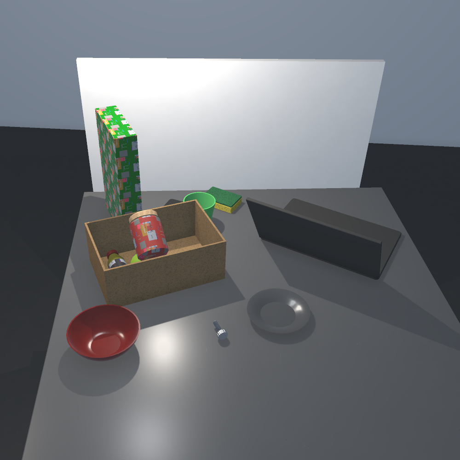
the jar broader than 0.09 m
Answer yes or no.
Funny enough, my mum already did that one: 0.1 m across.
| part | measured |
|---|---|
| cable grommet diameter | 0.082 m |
Yes.

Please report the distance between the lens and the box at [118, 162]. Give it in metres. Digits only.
1.81

